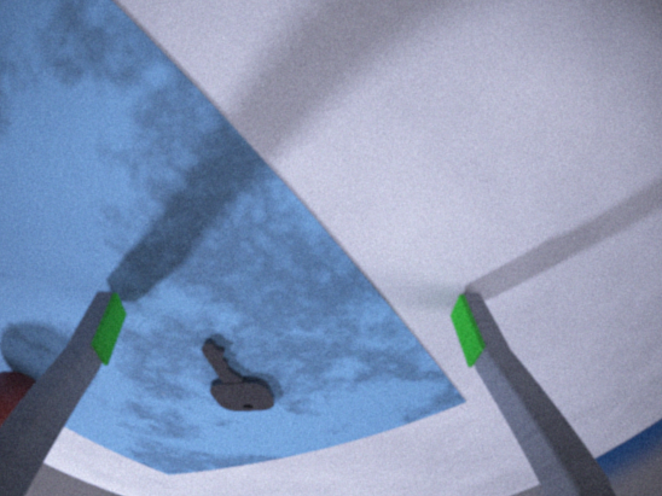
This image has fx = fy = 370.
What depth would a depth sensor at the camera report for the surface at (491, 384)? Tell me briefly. 0.08 m.
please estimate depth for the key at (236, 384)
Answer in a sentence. It's roughly 0.12 m from the lens.
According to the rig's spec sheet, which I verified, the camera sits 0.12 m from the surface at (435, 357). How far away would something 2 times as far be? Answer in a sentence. It works out to 0.24 m.
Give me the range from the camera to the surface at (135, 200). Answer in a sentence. It's 0.07 m away.
